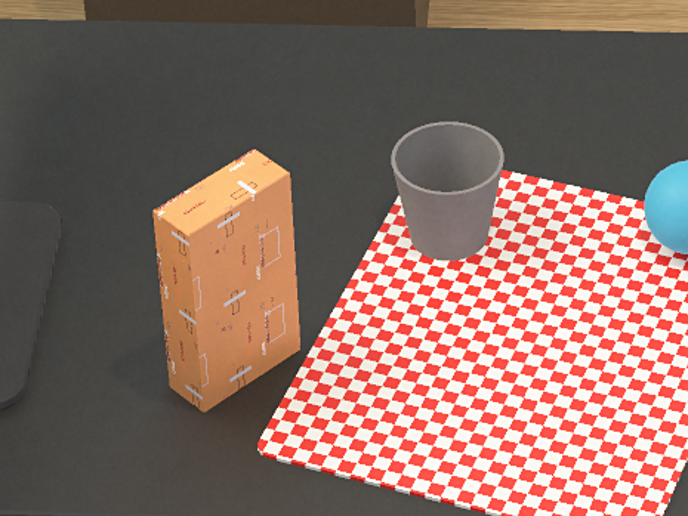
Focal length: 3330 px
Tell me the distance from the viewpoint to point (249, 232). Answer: ~7.6 feet.
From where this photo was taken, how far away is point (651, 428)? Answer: ~7.7 feet.
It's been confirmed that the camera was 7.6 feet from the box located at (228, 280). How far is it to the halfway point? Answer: 3.8 feet.
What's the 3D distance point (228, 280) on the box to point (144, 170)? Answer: ~0.9 feet.
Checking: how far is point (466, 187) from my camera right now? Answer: ~8.2 feet.
